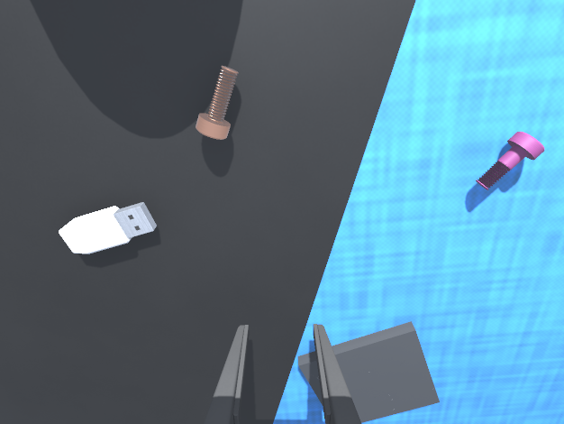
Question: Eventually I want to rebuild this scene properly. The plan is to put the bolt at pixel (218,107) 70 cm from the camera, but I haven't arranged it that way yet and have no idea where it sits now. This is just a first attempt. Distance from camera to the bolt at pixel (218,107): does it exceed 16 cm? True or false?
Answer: False

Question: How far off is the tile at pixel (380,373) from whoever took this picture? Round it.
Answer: 18 cm

